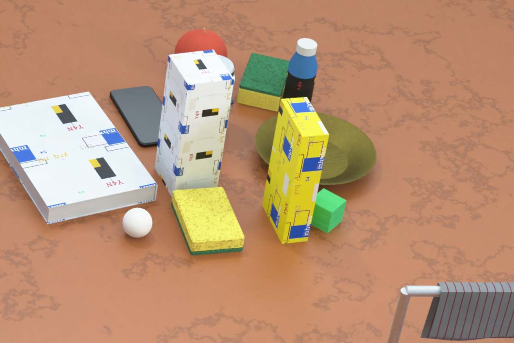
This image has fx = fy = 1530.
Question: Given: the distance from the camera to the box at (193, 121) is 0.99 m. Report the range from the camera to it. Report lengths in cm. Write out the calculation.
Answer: Distance from the camera = 99.0 cm (your figure)
Answer: 99.0 cm
